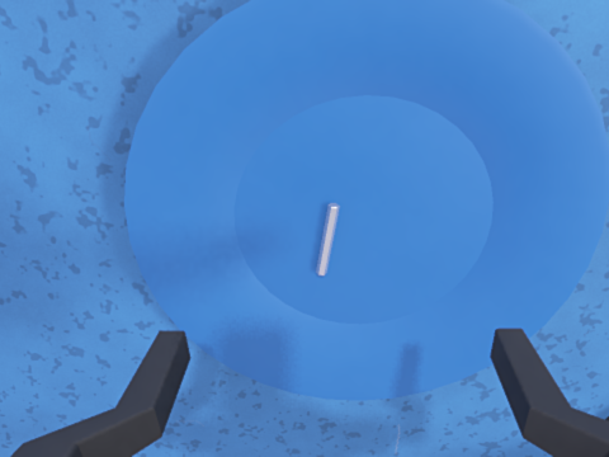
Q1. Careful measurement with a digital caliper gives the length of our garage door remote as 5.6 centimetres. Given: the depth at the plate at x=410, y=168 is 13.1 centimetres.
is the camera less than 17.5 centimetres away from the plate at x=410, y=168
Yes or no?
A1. yes

